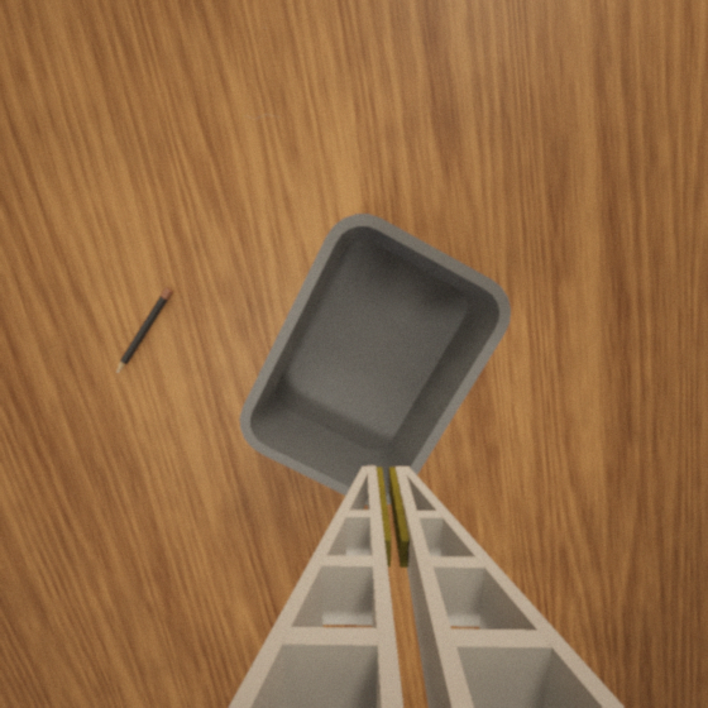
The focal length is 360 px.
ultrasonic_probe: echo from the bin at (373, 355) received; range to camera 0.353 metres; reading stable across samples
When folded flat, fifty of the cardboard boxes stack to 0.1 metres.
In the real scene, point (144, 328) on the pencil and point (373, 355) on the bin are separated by 0.223 metres, point to point.
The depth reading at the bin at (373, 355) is 0.353 metres.
